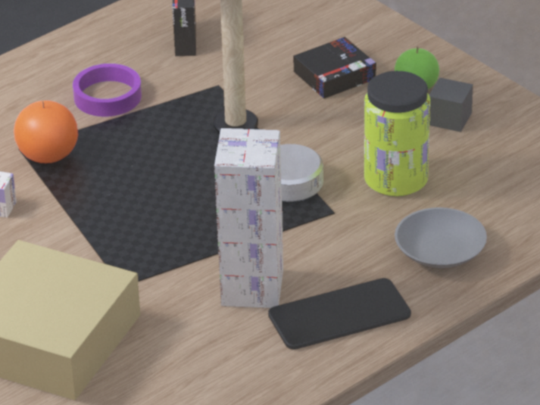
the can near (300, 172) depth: 2.92m
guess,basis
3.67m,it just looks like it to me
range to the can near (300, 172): 2.92m
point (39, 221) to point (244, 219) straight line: 0.34m
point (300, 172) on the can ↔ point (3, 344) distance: 0.49m
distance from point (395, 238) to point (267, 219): 0.21m
